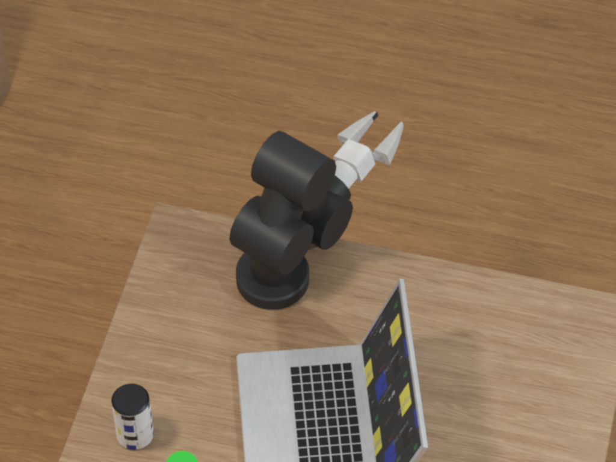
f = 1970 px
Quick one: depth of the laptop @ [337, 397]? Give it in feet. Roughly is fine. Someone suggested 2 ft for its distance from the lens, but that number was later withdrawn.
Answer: 12 ft
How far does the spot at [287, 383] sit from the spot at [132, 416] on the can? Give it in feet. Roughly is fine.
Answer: 1 ft
